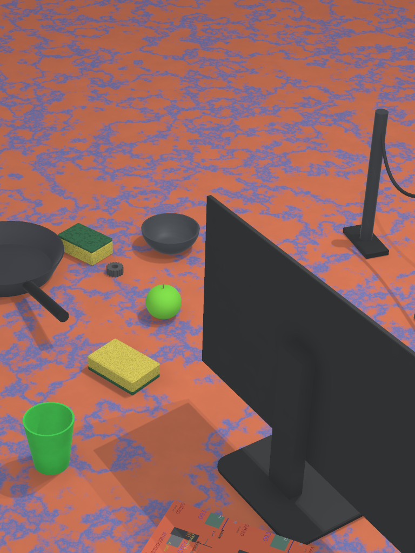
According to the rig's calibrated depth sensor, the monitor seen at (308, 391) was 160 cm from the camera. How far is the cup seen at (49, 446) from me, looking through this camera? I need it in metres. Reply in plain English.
1.71 m from the camera.

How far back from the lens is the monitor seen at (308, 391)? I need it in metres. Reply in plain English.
That's given as 1.6 m.

